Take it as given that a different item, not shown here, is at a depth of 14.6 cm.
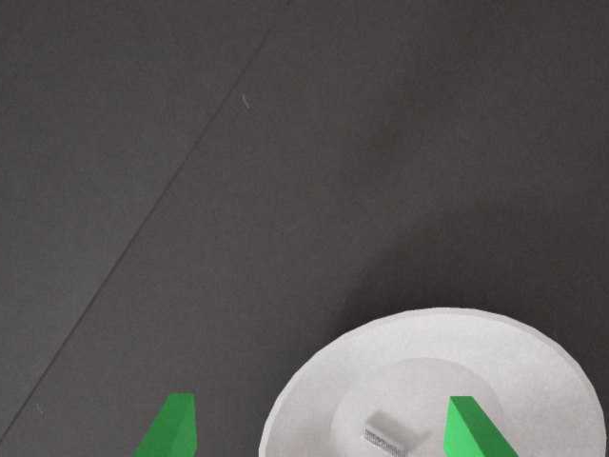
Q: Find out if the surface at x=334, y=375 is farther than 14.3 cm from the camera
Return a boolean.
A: true
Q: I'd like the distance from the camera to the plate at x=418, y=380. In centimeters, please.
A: 18.4
